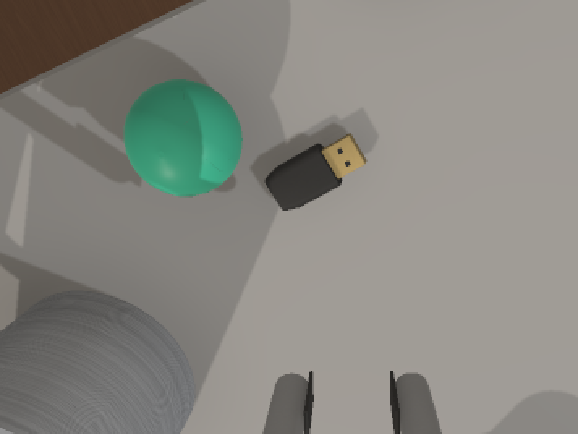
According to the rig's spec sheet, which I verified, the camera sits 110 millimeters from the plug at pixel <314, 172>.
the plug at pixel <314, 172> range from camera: 110 millimeters
